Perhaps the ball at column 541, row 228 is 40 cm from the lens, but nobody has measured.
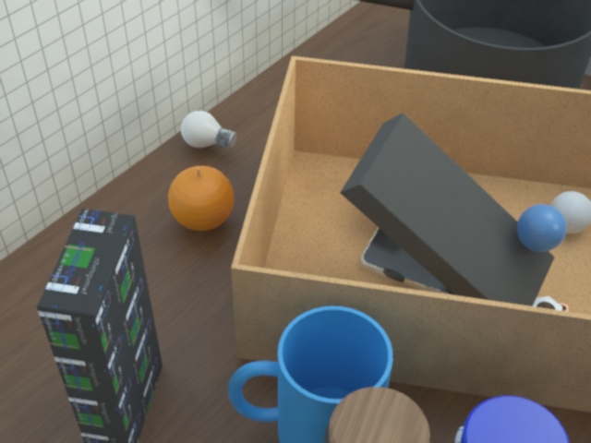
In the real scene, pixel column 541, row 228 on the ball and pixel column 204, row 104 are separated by 47.2 cm, point to point.
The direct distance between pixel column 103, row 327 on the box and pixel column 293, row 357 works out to 16 cm.
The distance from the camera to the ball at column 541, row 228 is 70.1 cm.
